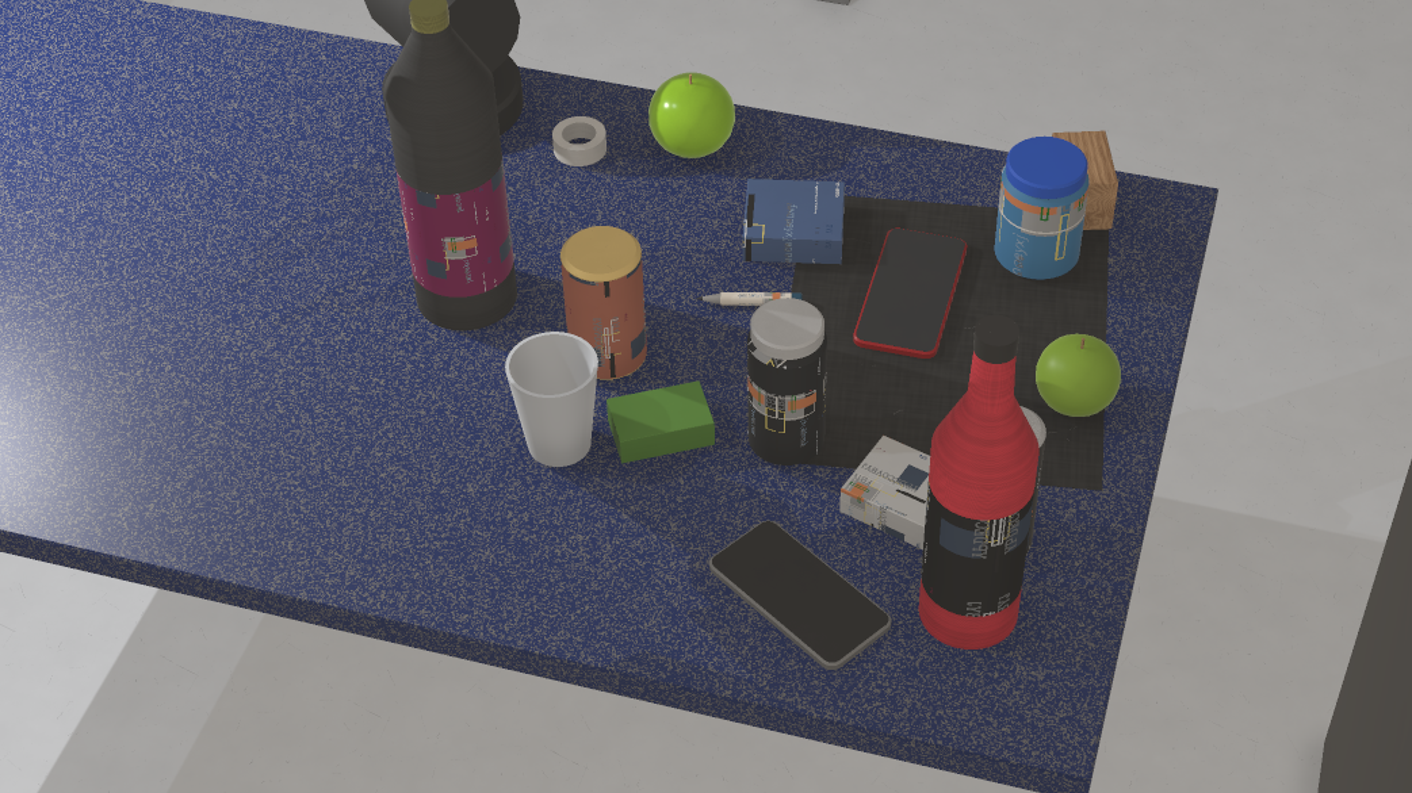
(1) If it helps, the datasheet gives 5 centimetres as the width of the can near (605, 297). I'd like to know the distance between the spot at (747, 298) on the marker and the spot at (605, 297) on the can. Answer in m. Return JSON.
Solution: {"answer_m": 0.13}
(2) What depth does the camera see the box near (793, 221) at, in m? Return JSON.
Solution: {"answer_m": 1.56}
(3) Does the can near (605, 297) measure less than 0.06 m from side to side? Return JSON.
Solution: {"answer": true}
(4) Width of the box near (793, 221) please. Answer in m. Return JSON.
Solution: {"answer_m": 0.07}
